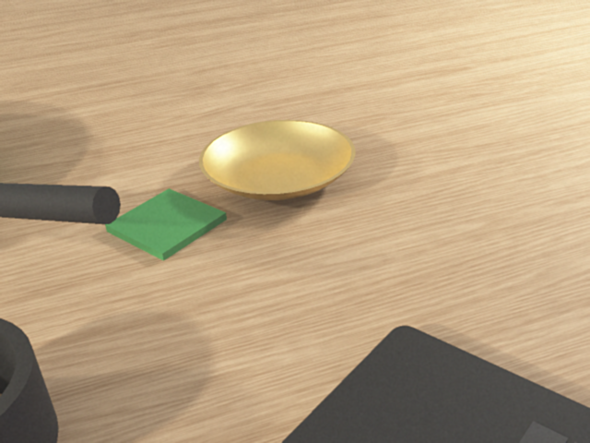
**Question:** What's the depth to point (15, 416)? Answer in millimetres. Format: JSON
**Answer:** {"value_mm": 300}

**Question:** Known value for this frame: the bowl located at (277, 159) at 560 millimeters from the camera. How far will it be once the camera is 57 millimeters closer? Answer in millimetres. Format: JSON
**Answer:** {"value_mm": 503}

